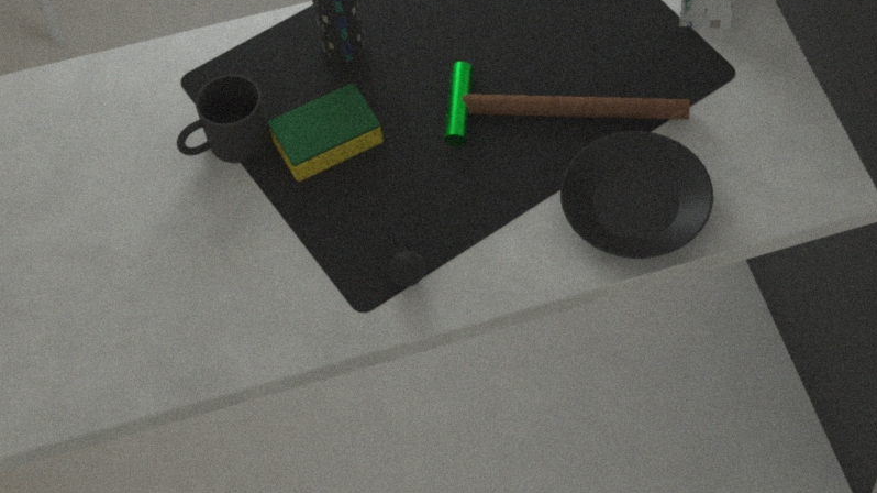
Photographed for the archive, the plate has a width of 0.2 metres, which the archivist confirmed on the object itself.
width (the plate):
0.2 metres
